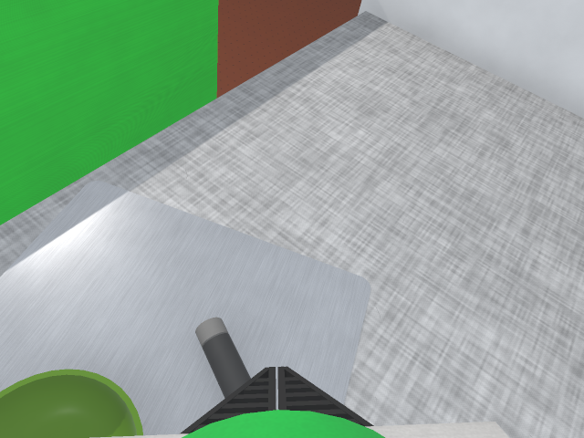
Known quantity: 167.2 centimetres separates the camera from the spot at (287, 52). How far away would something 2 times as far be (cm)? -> 334.4 centimeters
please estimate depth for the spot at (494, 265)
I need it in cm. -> about 34.4 centimeters
